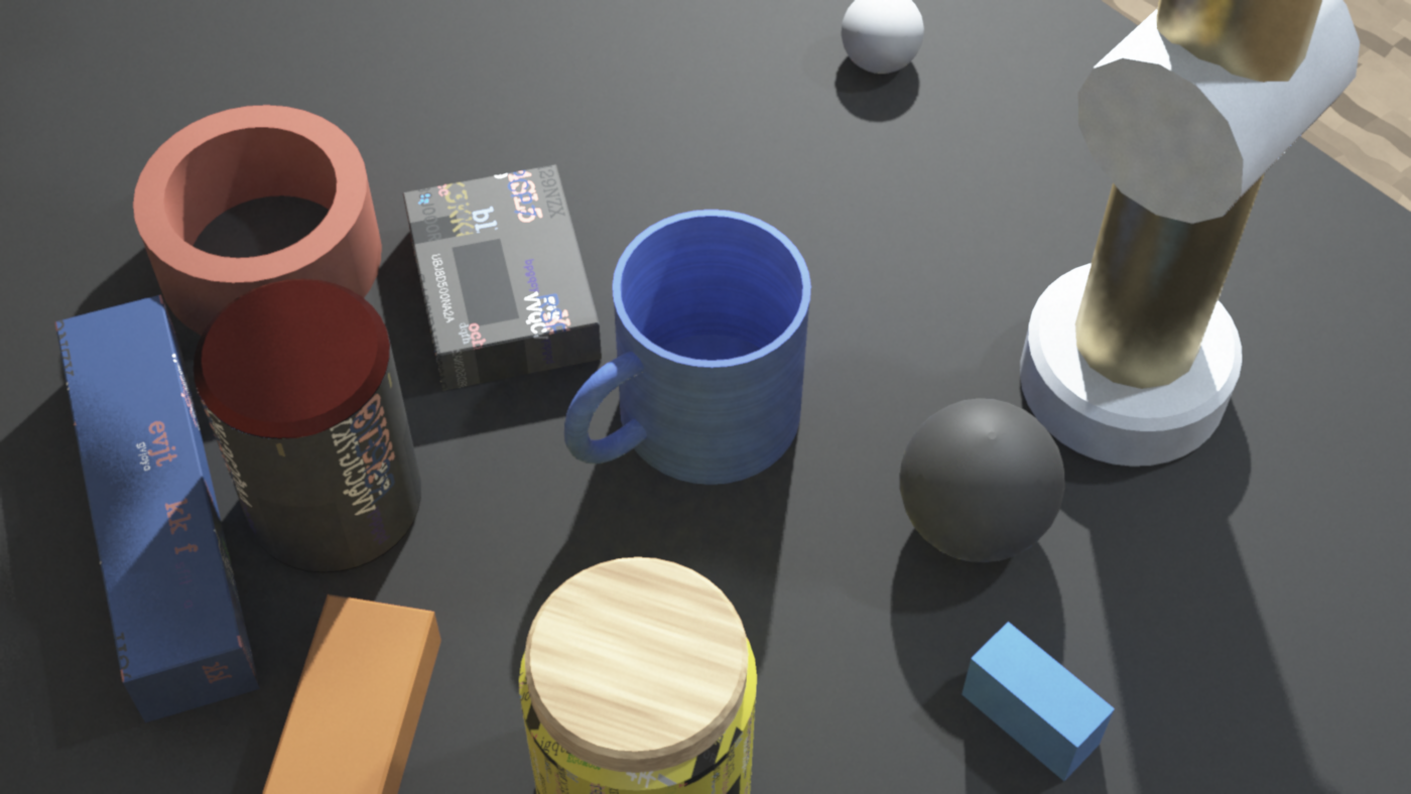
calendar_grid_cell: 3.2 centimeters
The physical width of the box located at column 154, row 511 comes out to 4.8 centimeters.
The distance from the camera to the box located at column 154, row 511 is 76.8 centimeters.
